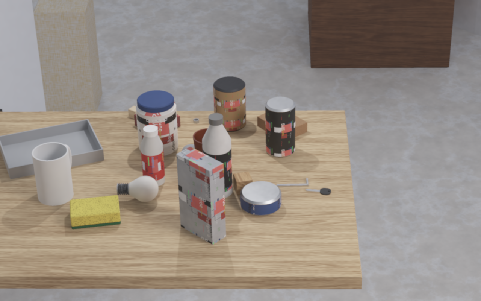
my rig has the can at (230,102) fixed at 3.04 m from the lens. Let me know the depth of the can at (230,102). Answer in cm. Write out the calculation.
Distance from the camera = 304.0 cm (as stated)
So the depth is 304.0 cm.
